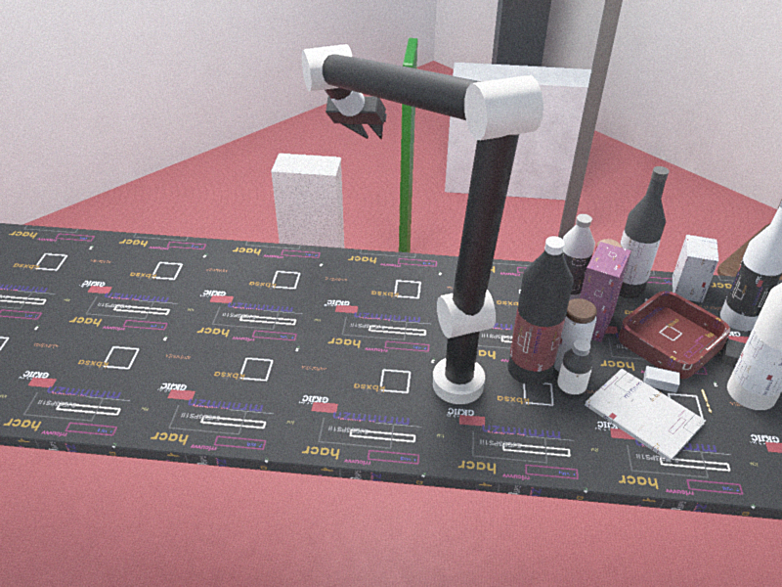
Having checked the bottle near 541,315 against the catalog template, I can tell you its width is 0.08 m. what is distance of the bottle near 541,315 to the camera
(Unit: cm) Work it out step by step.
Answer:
Real size ≈ 8.0 cm (as stated)
Edges: (518, 306), (565, 315)
Size in the image = √((565 − 518)² + (315 − 306)²) = 48 px
Focal length ≈ 730 px
Distance from the camera = focal length × real size / size in the image = 730 × 8.0 / 48 = 121.7 cm
